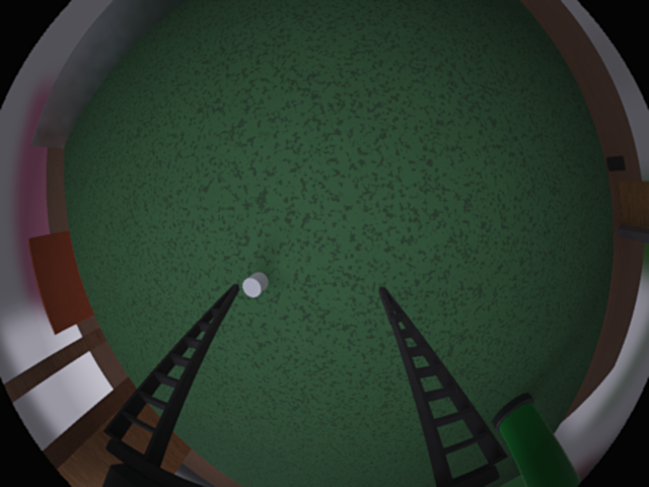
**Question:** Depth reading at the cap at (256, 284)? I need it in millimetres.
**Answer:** 188

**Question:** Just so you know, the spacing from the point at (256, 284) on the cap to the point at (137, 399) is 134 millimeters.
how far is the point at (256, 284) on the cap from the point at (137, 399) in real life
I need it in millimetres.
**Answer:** 134

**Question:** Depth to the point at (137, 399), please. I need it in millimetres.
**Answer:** 47

